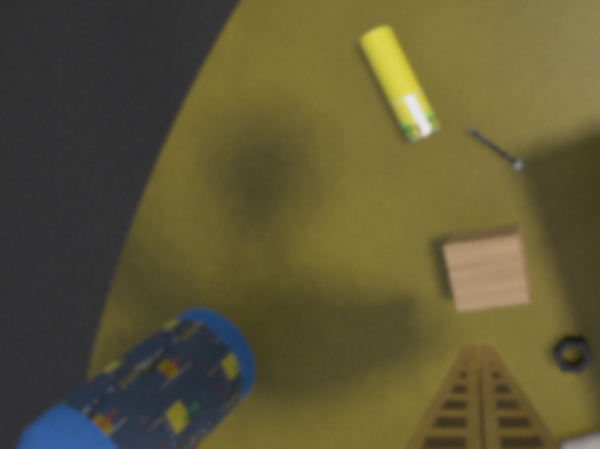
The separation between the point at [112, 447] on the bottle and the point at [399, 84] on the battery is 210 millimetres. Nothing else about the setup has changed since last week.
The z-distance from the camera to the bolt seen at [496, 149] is 219 millimetres.
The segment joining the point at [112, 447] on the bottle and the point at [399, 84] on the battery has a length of 210 millimetres.
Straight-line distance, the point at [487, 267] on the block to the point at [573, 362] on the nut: 76 millimetres.
